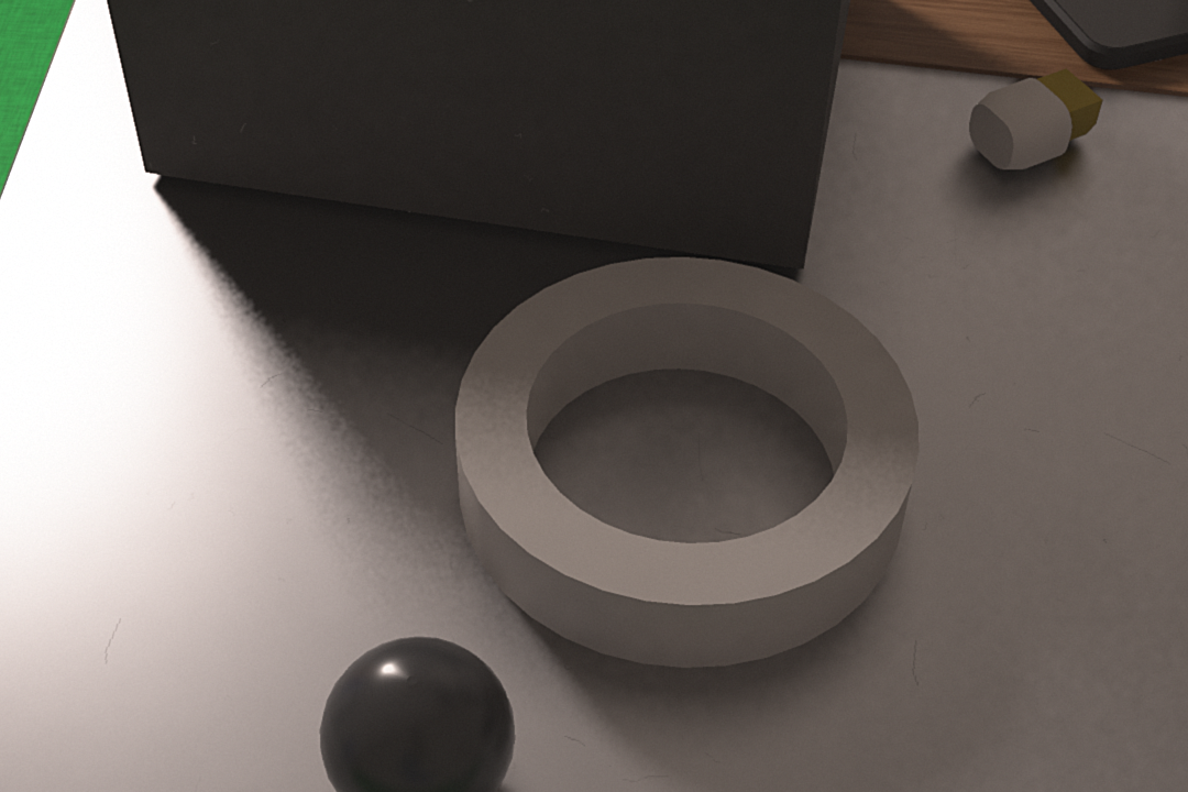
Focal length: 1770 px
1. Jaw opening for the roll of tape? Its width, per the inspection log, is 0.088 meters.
0.088 meters
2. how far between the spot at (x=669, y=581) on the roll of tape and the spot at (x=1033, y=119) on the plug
About 0.167 meters
